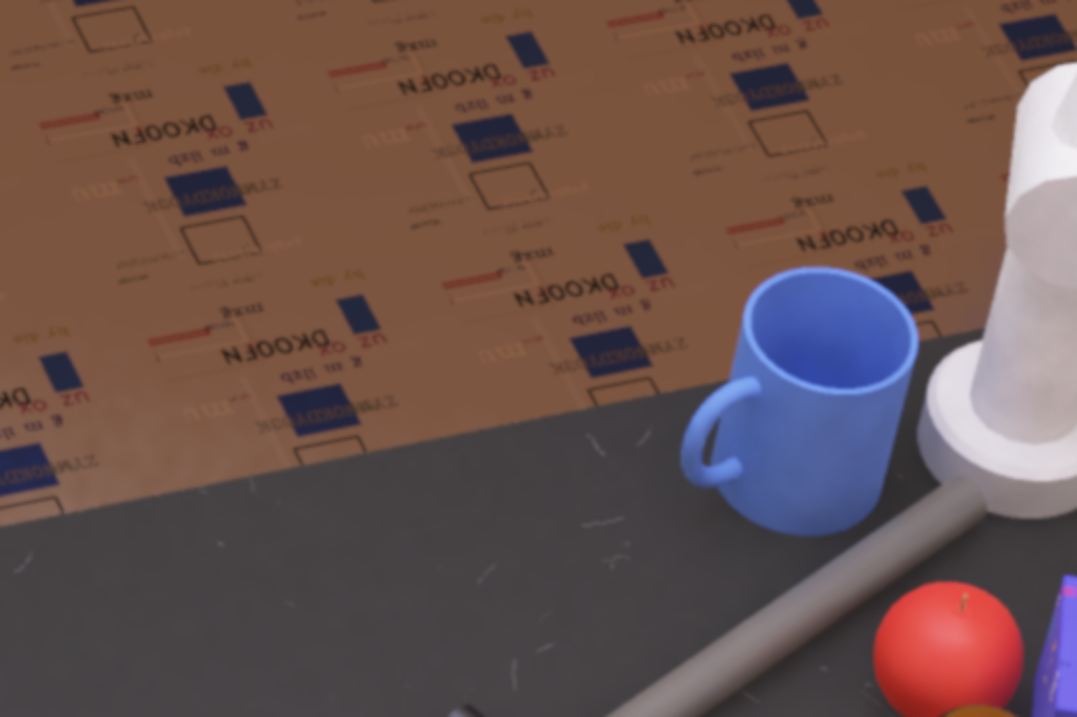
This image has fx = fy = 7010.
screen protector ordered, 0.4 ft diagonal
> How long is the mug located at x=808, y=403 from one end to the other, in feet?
0.4 ft
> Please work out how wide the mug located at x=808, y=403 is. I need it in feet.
0.3 ft
